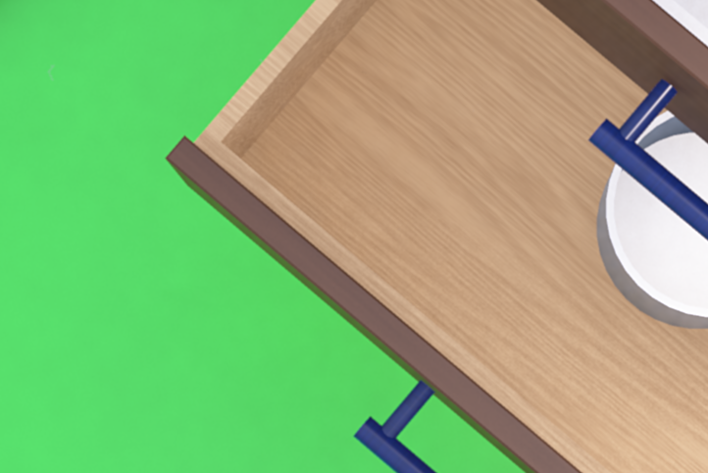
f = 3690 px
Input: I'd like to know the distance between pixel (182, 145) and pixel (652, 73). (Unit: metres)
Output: 0.2 m
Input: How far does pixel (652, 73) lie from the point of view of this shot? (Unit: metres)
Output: 1.38 m
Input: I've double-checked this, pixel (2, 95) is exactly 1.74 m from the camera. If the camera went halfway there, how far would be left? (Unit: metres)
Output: 0.87 m
